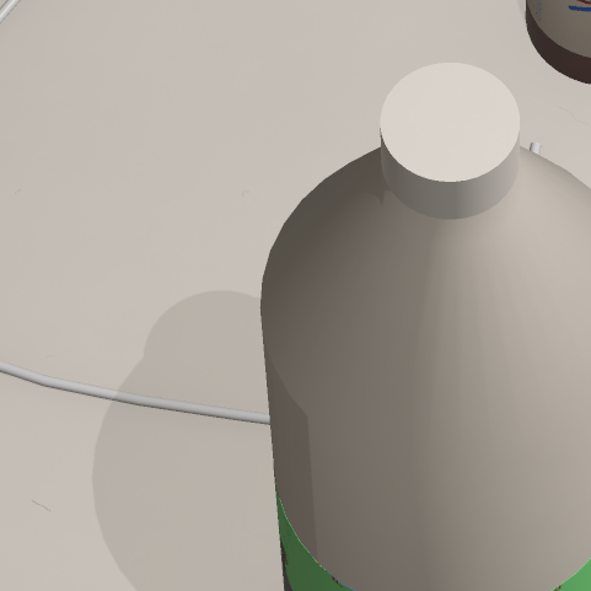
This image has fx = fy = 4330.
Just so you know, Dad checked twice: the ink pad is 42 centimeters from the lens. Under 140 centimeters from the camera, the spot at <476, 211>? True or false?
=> True.
